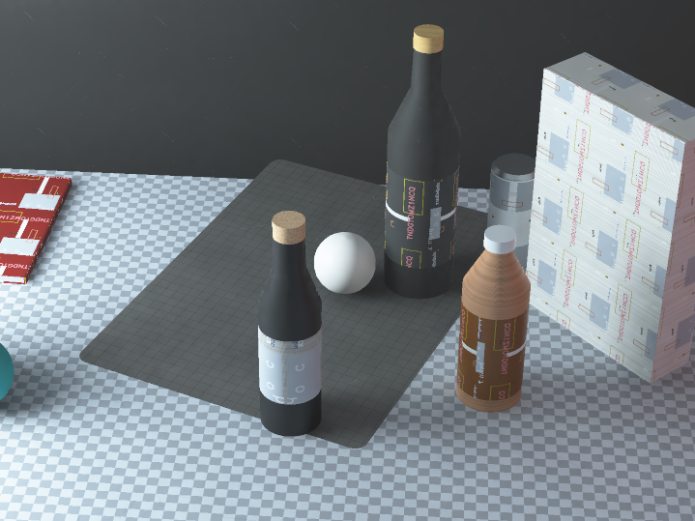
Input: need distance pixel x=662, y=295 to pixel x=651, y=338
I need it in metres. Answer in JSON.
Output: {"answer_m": 0.06}
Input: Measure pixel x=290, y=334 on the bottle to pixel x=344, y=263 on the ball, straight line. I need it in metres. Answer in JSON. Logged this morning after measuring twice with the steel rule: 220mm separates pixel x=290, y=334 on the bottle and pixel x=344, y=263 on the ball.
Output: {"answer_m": 0.22}
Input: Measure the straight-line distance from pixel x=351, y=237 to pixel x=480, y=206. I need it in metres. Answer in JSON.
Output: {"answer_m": 0.22}
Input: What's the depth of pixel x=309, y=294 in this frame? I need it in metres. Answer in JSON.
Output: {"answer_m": 1.45}
